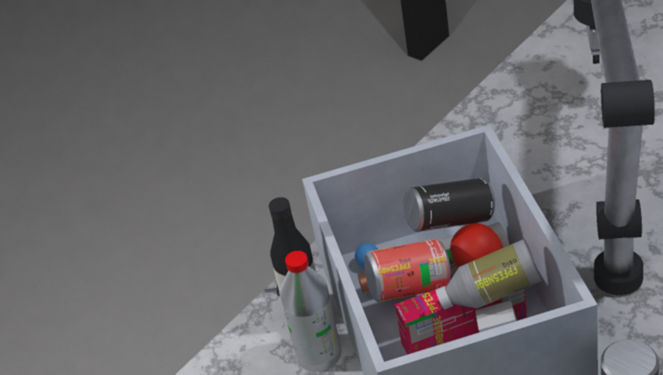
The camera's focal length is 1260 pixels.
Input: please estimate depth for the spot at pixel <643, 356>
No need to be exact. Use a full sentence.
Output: The scene depth at the spot at pixel <643, 356> is 1.6 metres.
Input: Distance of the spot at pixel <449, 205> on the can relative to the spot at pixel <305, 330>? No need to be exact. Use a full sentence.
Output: A string stretched from the spot at pixel <449, 205> on the can to the spot at pixel <305, 330> would measure 0.3 metres.
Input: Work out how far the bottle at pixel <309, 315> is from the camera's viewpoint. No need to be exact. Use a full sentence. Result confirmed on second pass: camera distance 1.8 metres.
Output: The distance from the camera to the bottle at pixel <309, 315> is 1.8 metres.
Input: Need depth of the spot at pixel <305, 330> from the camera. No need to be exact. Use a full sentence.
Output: Seen from the camera, the spot at pixel <305, 330> lies at a depth of 1.8 metres.
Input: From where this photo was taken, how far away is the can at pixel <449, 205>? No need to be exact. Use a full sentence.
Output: The depth of the can at pixel <449, 205> is 1.9 metres.
